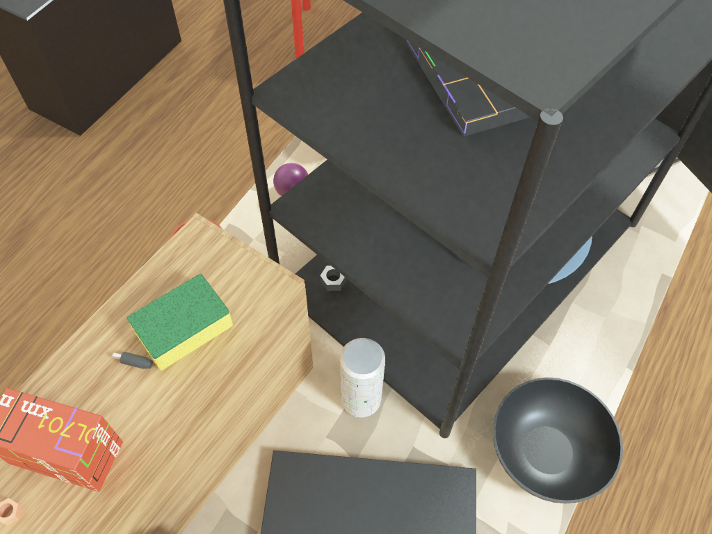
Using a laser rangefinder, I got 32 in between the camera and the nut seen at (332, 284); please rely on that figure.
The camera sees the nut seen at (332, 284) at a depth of 32 in.
